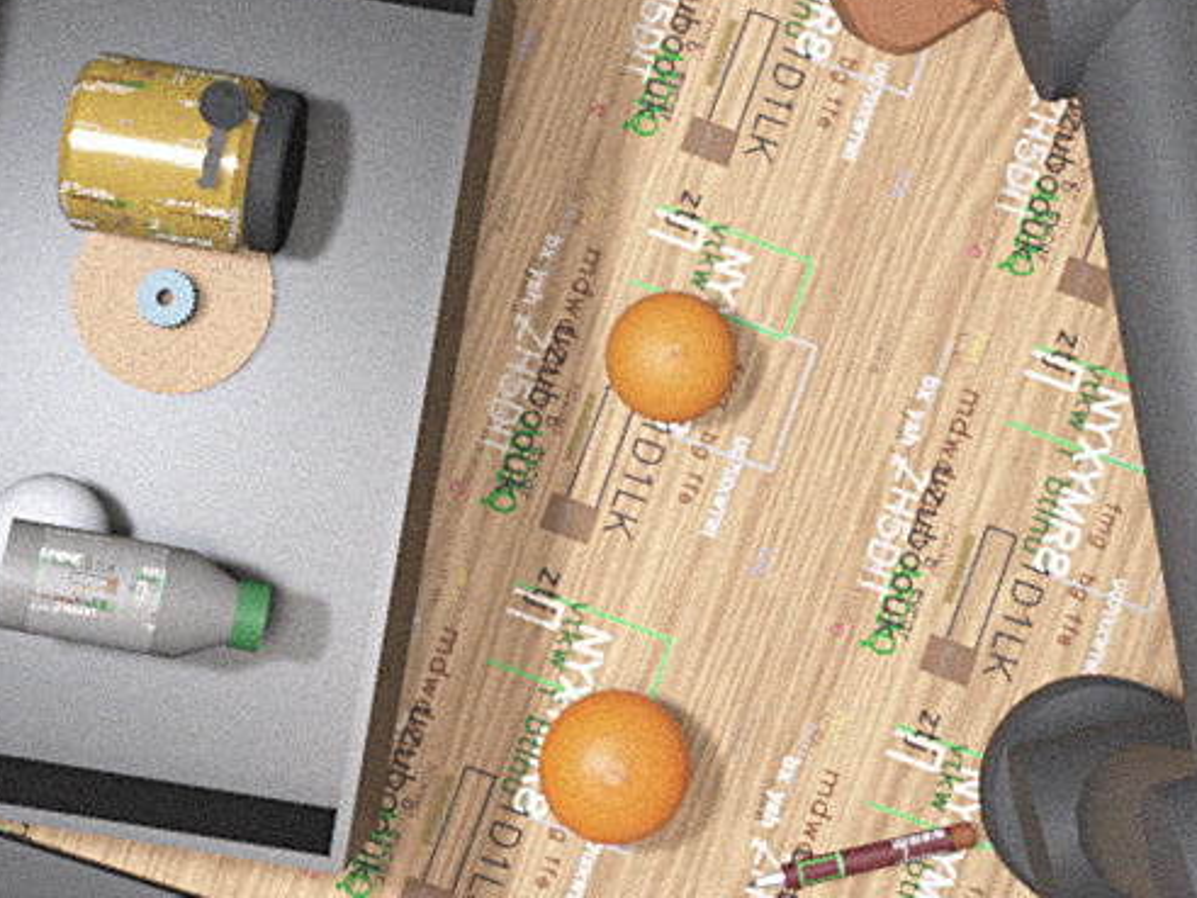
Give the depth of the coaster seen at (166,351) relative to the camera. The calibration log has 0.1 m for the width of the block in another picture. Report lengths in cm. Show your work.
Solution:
Physical size ≈ 9.0 cm
Edges: (70, 306), (266, 328)
Size in pixels = sqrt((266 - 70)^2 + (328 - 306)^2) = 197 px
Focal length ≈ 2850 px
Depth = focal length * physical size / size in pixels = 2850 * 9.0 / 197 = 130.2 cm
